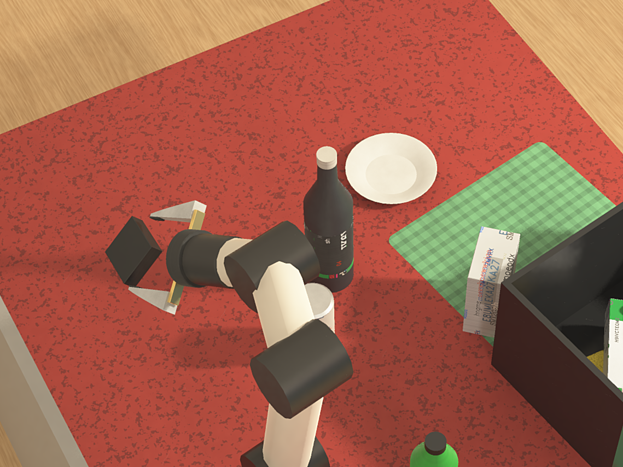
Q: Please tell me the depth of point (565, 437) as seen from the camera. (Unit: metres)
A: roughly 2.32 m
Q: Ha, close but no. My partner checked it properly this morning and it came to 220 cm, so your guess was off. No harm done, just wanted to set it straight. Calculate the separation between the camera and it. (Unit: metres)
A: 2.2 m
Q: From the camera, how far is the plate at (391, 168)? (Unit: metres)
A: roughly 2.51 m
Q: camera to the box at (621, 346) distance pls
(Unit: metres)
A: roughly 2.21 m
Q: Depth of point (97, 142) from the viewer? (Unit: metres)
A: roughly 2.56 m
